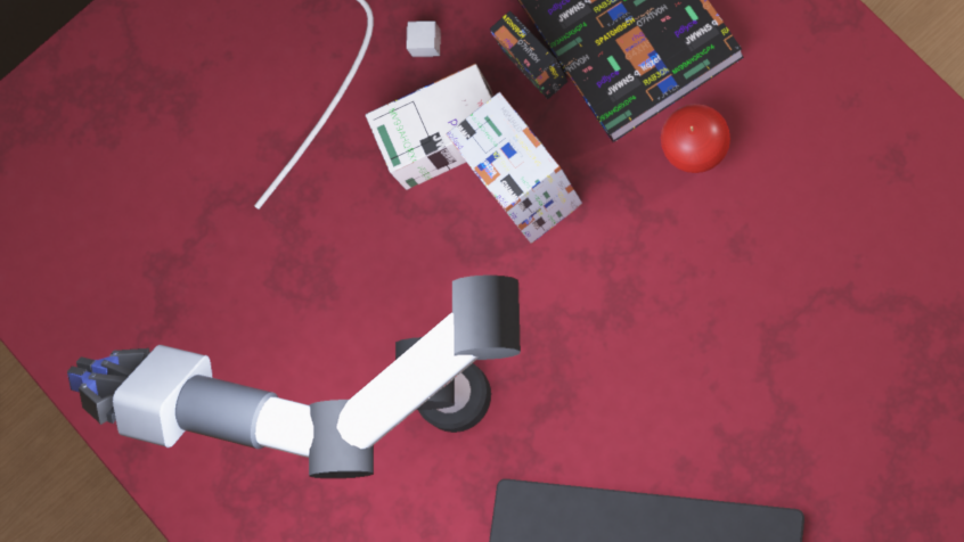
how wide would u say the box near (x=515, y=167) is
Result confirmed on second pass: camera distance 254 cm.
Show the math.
Distance ≈ 254.0 cm (your figure)
Edge pixels: (489, 188), (542, 146)
Size in the image = √((542 - 489)² + (188 - 146)²) = 68 px
Focal length ≈ 2130 px
True size = distance · size in the image / focal length = 254.0 · 68 / 2130 = 8.1 cm
